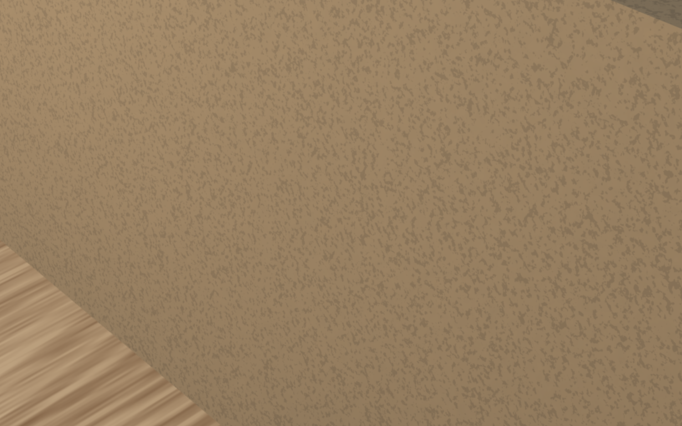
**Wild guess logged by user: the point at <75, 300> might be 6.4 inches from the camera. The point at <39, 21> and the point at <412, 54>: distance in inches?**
4.8 inches.

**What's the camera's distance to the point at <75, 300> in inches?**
13.9 inches.

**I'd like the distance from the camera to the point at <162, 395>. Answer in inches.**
12.8 inches.

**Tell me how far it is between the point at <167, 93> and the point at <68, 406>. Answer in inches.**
2.8 inches.

